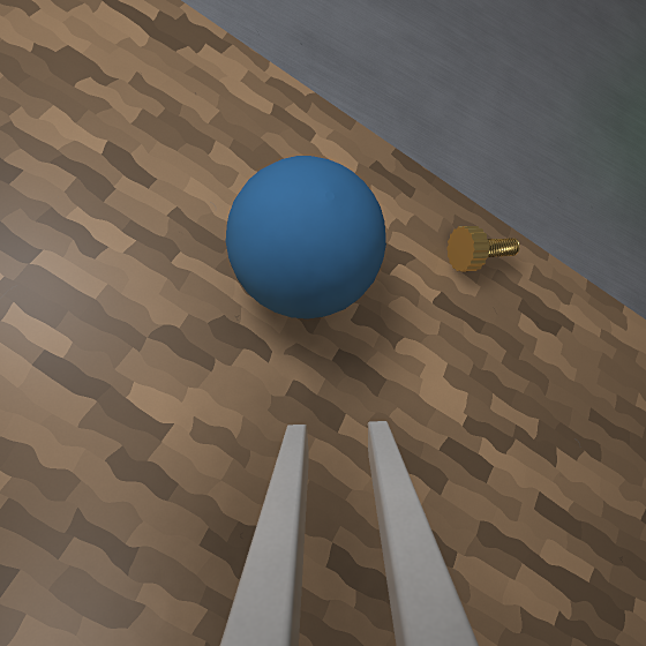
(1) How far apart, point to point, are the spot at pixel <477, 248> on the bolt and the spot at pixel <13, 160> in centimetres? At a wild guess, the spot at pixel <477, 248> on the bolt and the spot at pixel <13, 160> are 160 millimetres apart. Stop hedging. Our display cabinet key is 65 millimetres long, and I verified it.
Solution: 22
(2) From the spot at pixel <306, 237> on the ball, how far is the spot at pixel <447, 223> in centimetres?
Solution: 13
